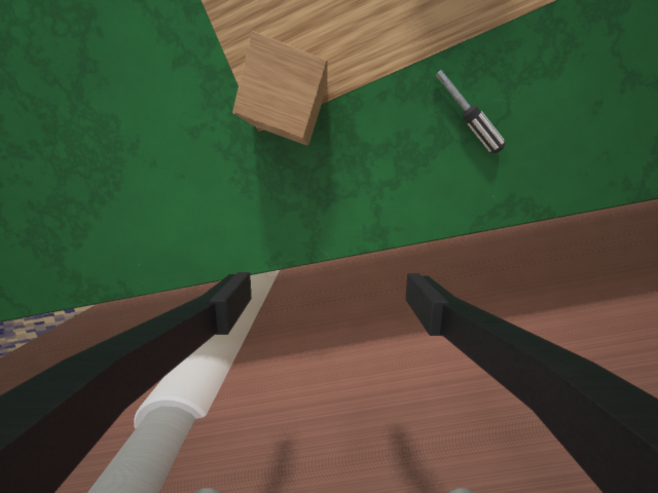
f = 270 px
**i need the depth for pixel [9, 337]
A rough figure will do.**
approx. 1.06 meters

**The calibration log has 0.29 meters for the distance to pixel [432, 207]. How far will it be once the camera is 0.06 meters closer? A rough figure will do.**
0.23 meters

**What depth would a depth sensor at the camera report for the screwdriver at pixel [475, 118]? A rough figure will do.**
approx. 0.25 meters

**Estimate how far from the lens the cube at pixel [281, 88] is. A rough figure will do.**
approx. 0.21 meters

